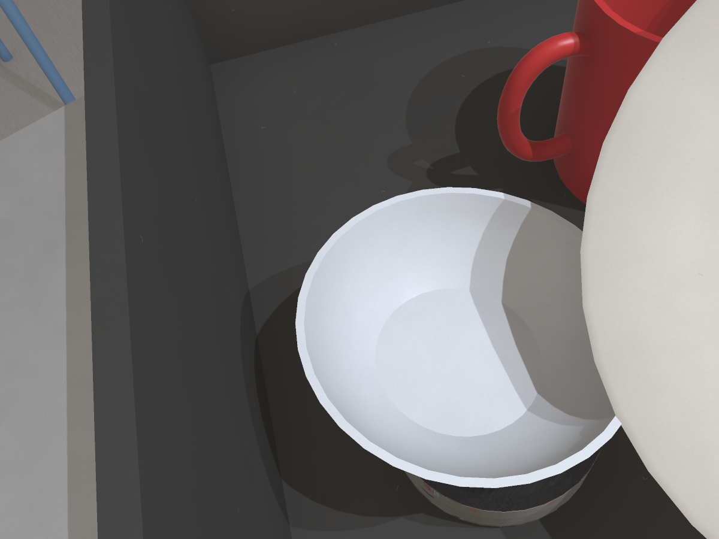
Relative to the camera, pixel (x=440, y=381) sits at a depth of 26.9cm.
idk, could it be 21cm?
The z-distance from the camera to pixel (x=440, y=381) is 26.9cm.
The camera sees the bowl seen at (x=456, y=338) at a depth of 28cm.
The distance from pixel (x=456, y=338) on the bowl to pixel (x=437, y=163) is 13.2cm.
